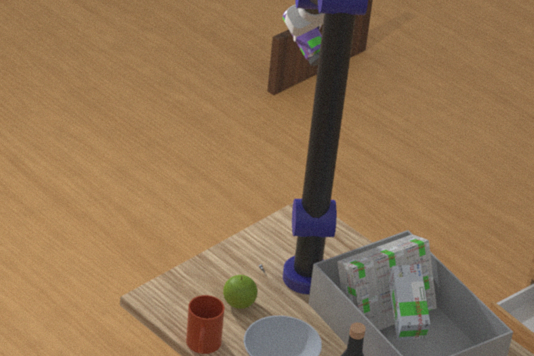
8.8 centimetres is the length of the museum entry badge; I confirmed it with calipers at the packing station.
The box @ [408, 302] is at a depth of 345 centimetres.
